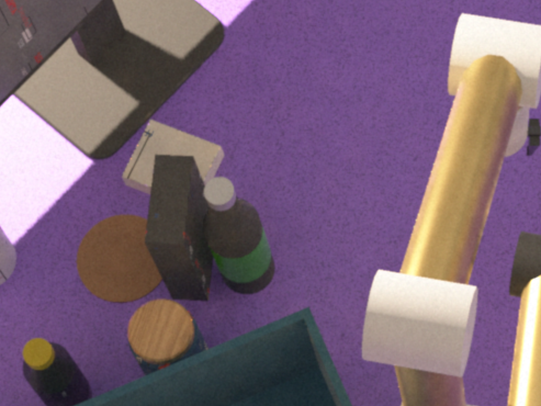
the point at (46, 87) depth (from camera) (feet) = 8.1
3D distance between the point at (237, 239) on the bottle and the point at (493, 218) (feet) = 1
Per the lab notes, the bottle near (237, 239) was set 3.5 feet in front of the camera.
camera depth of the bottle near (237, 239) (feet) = 3.5
